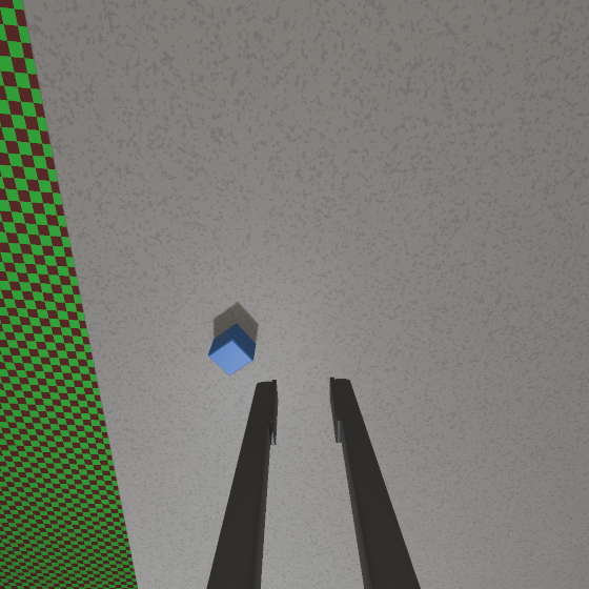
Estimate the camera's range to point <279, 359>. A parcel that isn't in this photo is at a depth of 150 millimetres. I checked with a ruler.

Roughly 371 millimetres

